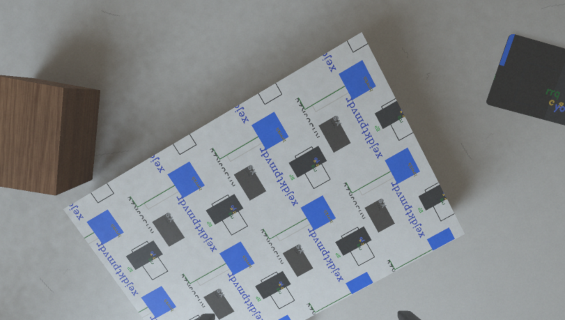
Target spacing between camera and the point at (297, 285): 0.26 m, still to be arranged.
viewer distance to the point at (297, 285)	0.25 m
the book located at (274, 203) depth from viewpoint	0.239 m
